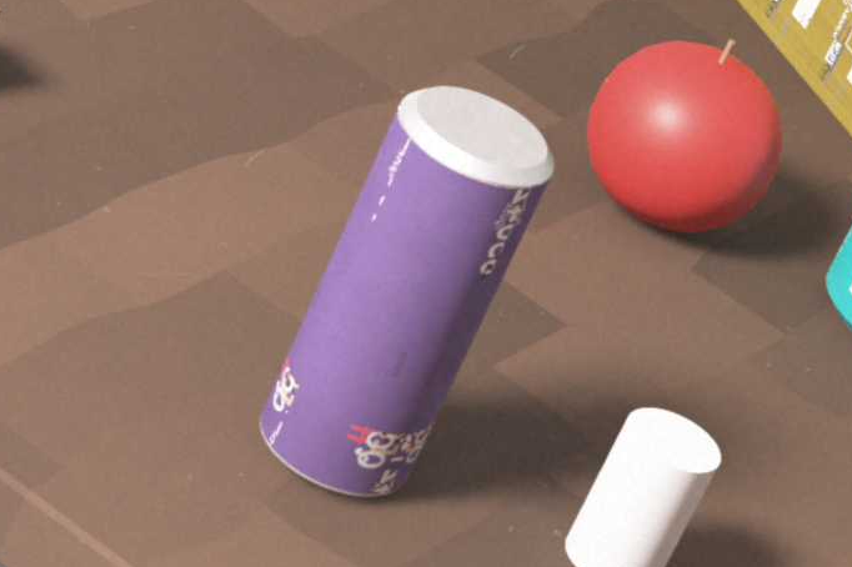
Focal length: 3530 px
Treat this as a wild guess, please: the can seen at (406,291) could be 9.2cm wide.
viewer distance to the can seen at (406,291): 111.6cm
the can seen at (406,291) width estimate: 5.2cm
